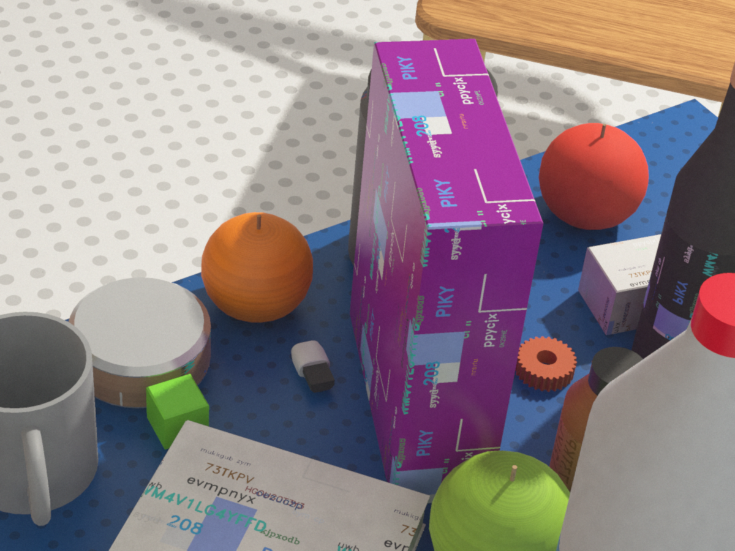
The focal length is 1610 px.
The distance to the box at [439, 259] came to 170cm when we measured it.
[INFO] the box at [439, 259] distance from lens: 170cm
